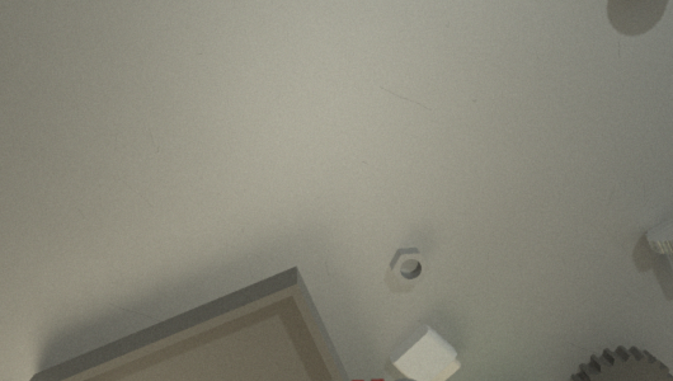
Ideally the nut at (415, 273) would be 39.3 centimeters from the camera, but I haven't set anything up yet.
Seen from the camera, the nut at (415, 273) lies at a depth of 27.2 centimeters.
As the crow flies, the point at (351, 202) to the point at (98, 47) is 13.2 centimeters.
